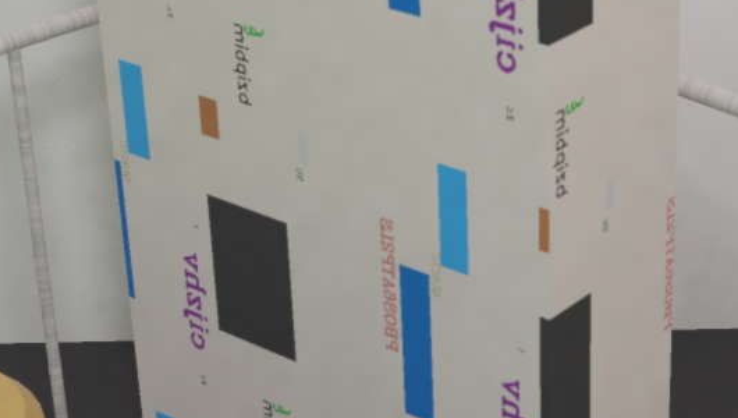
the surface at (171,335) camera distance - 61 centimeters
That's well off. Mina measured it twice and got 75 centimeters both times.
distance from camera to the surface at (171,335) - 75 centimeters
